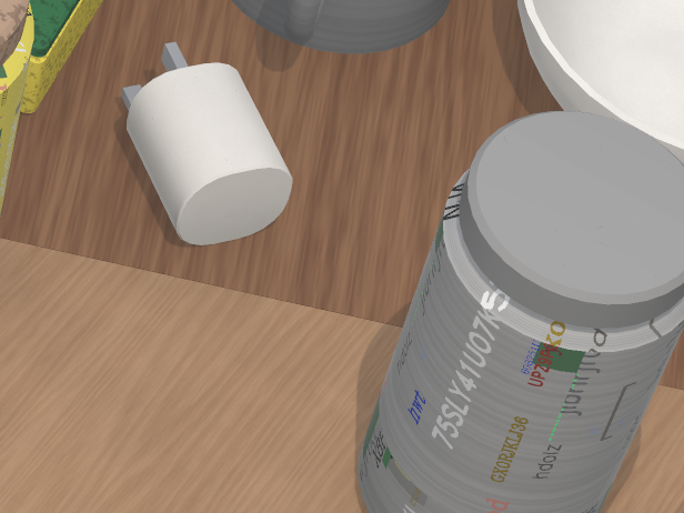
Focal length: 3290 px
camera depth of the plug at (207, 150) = 106 cm
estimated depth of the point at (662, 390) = 108.3 cm
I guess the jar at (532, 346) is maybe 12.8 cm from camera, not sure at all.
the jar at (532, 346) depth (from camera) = 92.3 cm
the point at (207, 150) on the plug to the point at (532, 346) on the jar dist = 17.8 cm
